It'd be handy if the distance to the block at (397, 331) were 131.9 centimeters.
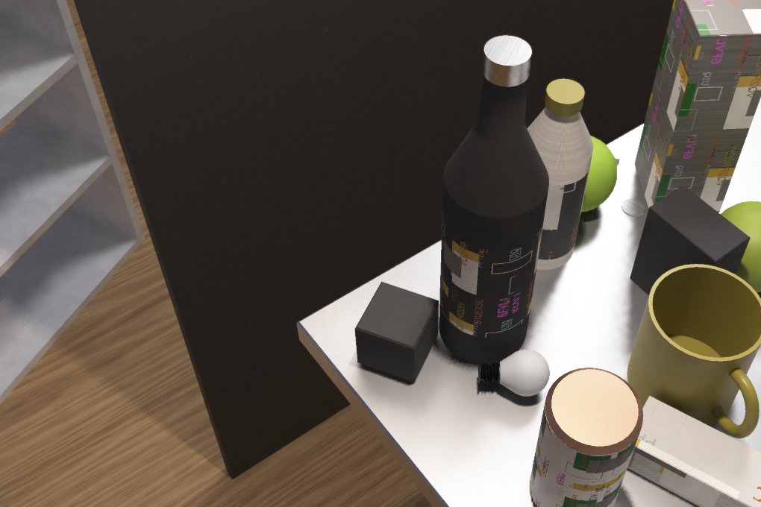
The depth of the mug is 79.4 centimeters.
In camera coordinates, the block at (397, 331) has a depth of 74.4 centimeters.
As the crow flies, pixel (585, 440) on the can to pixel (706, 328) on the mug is 22.7 centimeters.
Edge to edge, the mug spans 8.6 centimeters.
